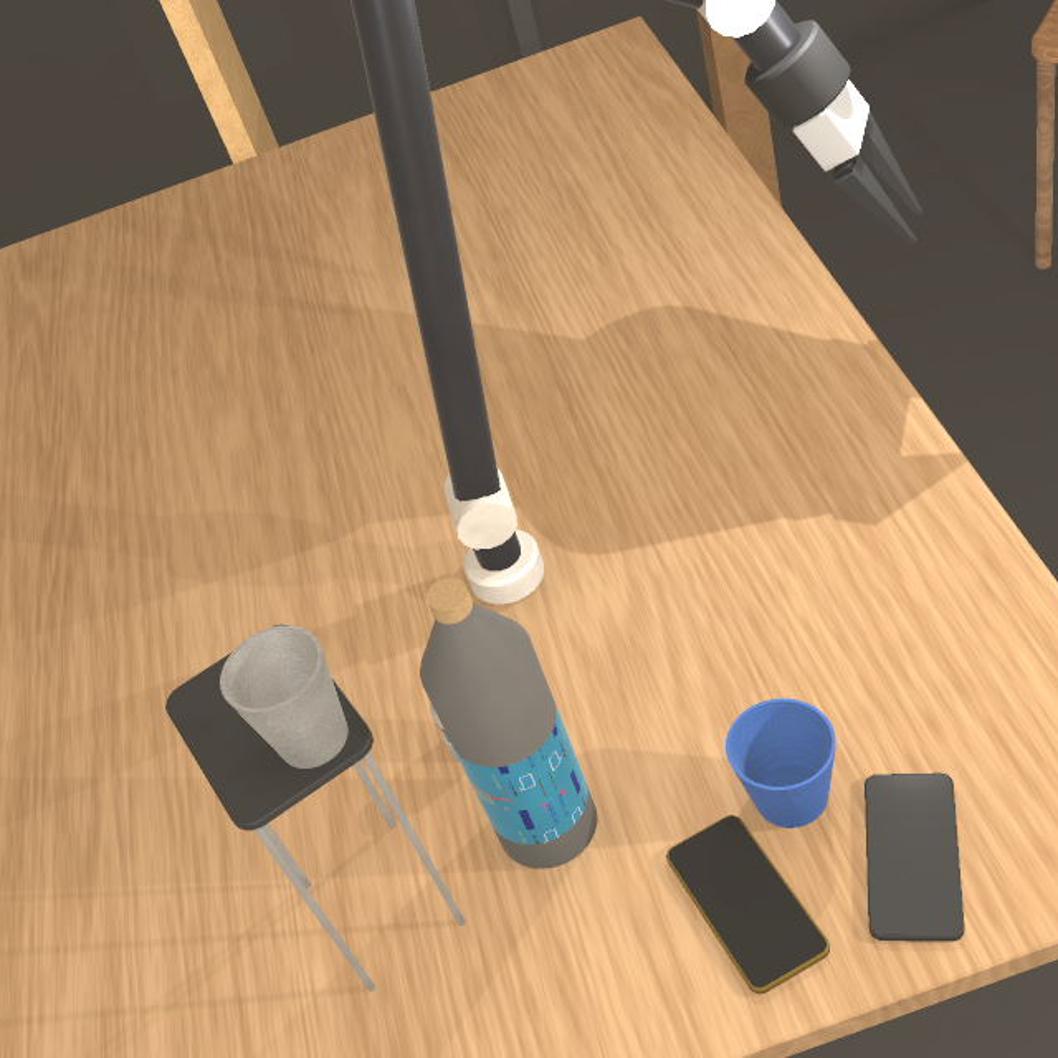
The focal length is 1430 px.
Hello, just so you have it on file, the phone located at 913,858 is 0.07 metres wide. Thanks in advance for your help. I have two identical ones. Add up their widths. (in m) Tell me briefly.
That comes to 0.14 metres.
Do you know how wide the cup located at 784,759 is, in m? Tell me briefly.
0.08 metres wide.
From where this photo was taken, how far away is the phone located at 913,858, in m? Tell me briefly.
The camera is 1.14 metres from the phone located at 913,858.
